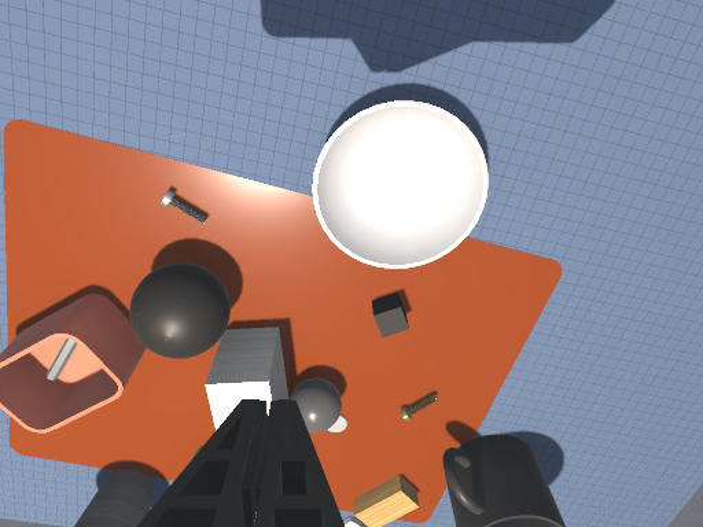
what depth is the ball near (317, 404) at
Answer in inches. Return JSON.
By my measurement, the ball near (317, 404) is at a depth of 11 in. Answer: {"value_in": 11}
